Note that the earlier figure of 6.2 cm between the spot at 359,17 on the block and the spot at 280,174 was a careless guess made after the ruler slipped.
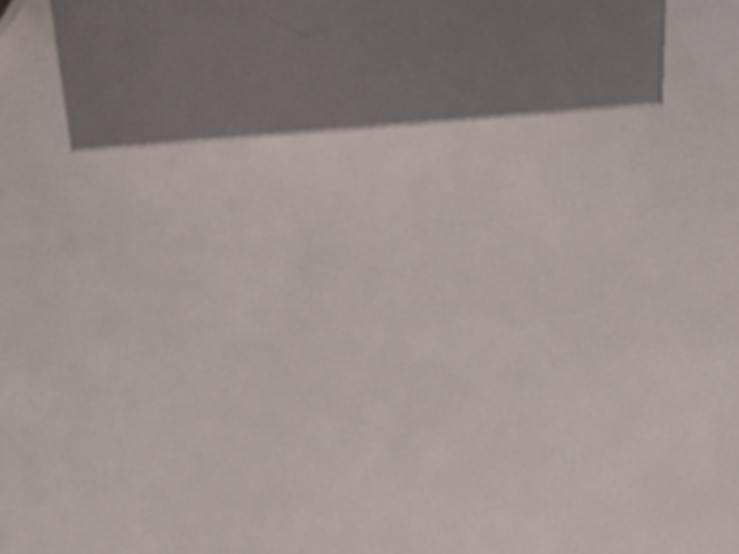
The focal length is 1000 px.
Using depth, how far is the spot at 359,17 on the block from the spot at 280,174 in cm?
5.4 centimetres
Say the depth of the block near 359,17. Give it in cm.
16.3 centimetres
